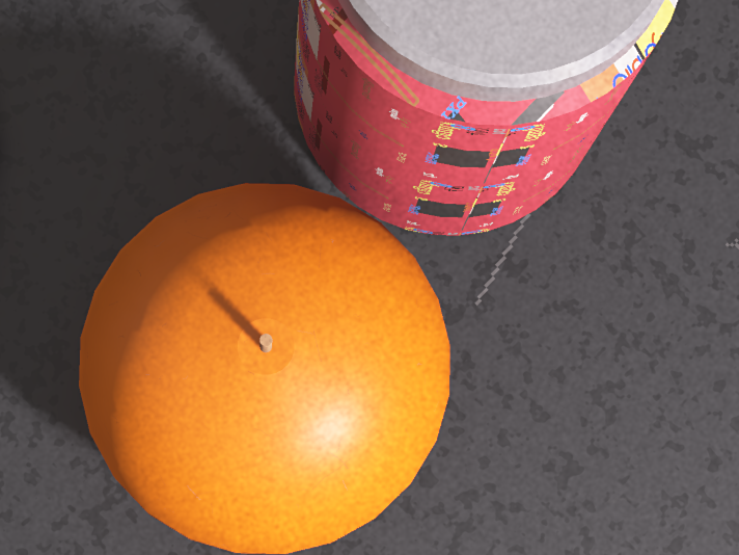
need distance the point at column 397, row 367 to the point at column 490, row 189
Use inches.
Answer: 1.7
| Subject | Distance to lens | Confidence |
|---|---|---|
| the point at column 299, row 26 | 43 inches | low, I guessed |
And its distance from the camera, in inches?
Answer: 20.6
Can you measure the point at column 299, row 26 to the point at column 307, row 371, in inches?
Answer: 2.9
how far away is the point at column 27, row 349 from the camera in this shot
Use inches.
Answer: 22.9
